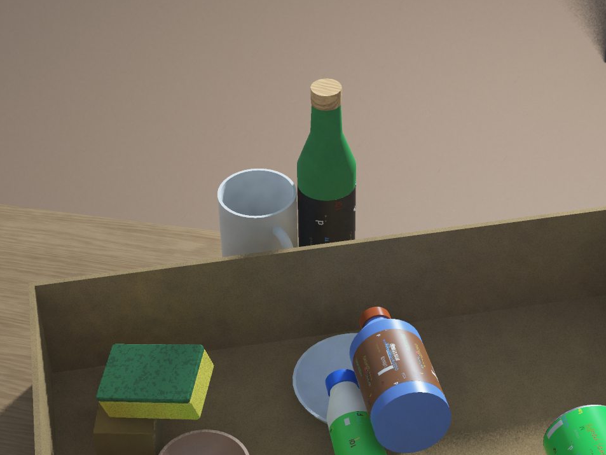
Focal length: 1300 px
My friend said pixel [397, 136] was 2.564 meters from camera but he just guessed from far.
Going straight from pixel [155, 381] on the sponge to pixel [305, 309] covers 0.206 meters.
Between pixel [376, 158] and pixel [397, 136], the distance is 0.099 meters.
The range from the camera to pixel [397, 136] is 2.992 meters.
